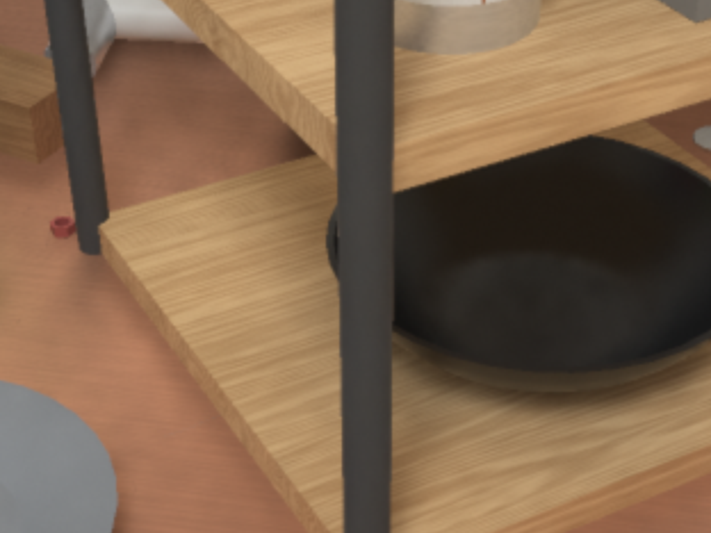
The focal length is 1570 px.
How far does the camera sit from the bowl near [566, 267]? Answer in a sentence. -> The camera is 64 centimetres from the bowl near [566, 267].
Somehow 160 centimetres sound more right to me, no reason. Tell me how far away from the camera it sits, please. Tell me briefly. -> Around 64 centimetres.
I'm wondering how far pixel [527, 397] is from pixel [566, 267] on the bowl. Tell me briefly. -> Approximately 8 centimetres.
